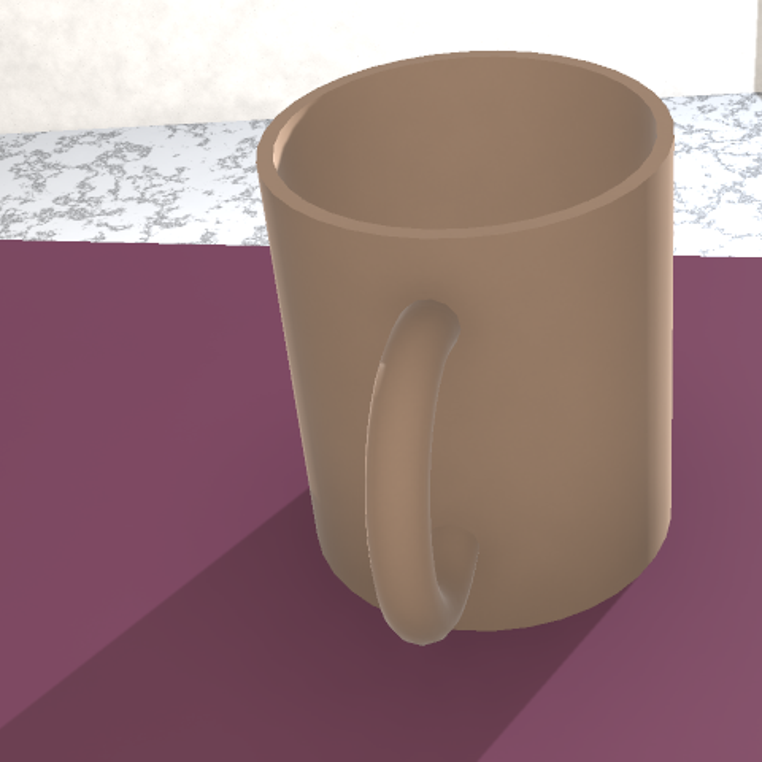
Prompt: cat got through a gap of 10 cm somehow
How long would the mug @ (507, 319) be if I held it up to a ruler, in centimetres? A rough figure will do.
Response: 11 cm

